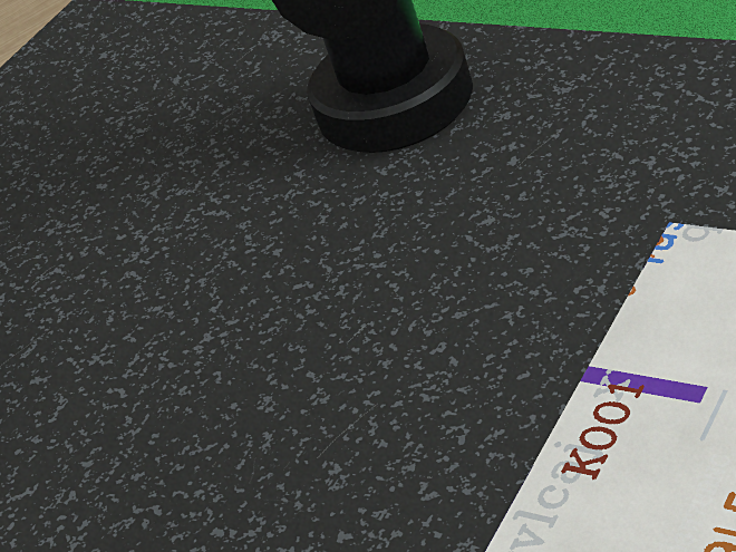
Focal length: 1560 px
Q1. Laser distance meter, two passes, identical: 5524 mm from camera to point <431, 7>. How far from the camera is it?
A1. The camera depth at point <431, 7> is 5524 mm.

